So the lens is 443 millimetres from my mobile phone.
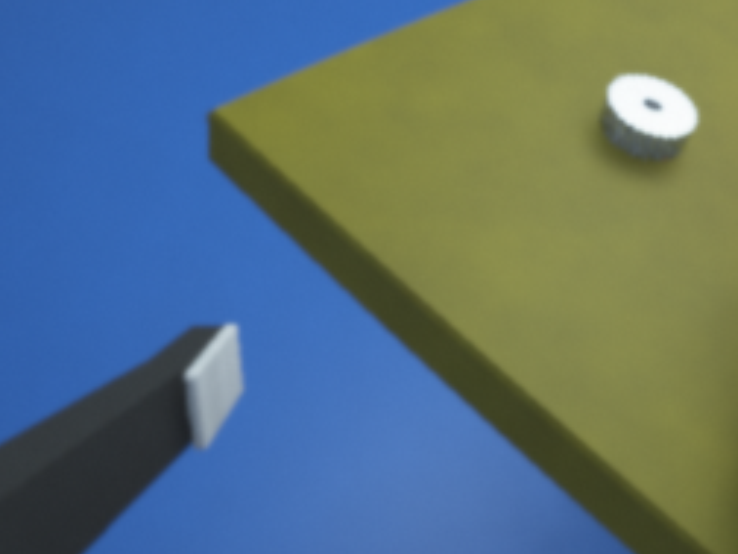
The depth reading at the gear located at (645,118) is 354 millimetres.
